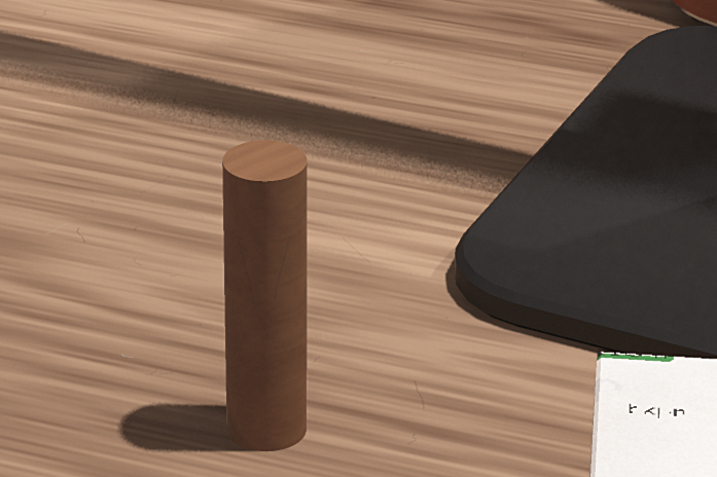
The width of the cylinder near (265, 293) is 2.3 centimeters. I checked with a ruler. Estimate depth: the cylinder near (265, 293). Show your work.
True size = 2.3 cm (as stated)
Edge pixels: (224, 295), (306, 295)
Size in the image = 306 − 224 = 82 px
Focal length ≈ 2860 px
Depth = focal length × true size / size in the image = 2860 × 2.3 / 82 = 80.2 cm
